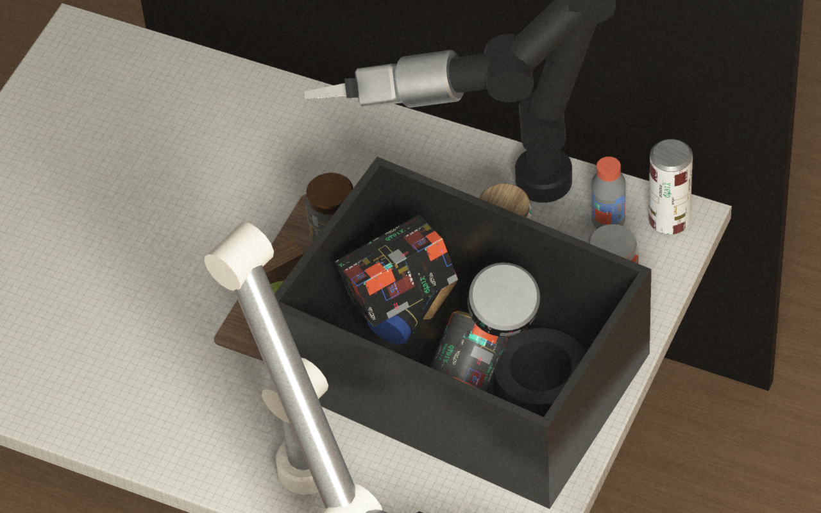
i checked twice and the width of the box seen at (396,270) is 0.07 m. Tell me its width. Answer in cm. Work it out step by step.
True span ≈ 7.0 cm (given)
Answer: 7.0 cm
